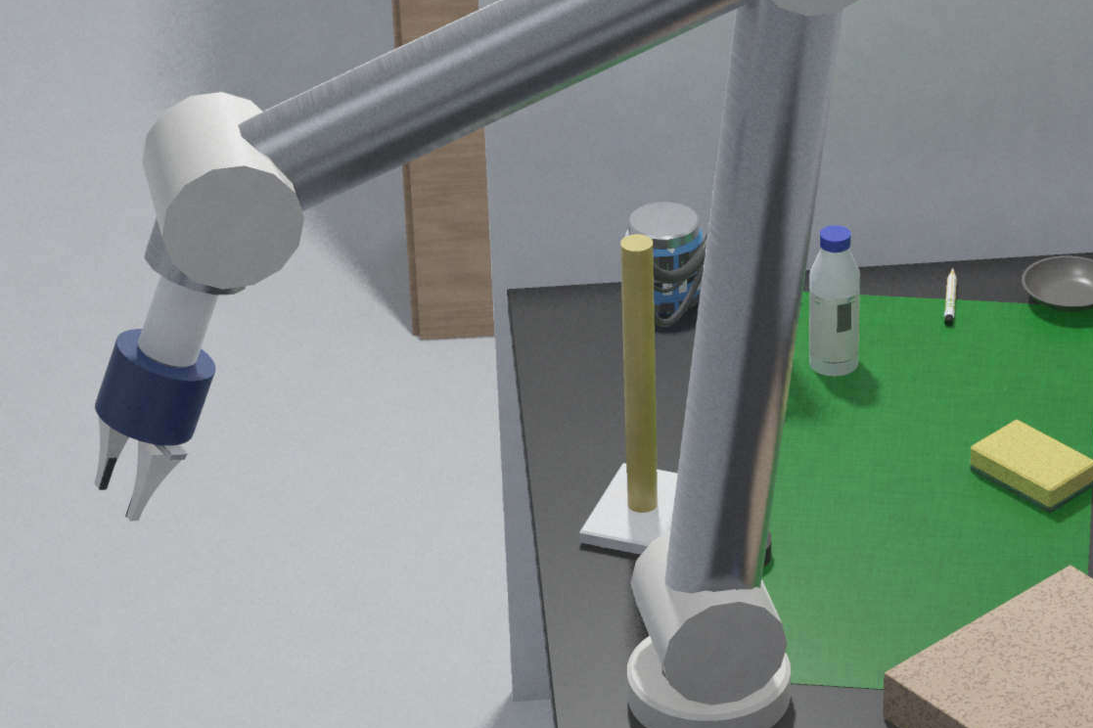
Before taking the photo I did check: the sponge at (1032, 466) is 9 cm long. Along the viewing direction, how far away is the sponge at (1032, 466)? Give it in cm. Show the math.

True span = 9.0 cm (your figure)
Endpoints: (983, 439), (1082, 492)
Span in pixels = √((1082 - 983)² + (492 - 439)²) = 112 px
Focal length ≈ 3710 px
Depth = focal length · true span / span in pixels = 3710 · 9.0 / 112 = 298.1 cm
